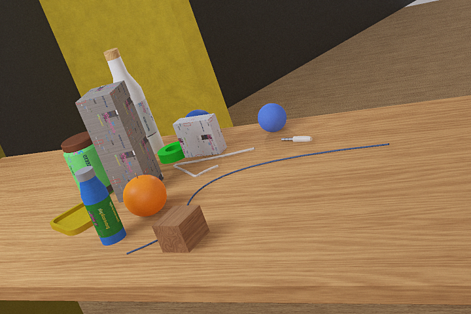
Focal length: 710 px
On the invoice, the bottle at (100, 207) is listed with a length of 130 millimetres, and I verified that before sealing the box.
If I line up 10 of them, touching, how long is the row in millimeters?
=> 1300
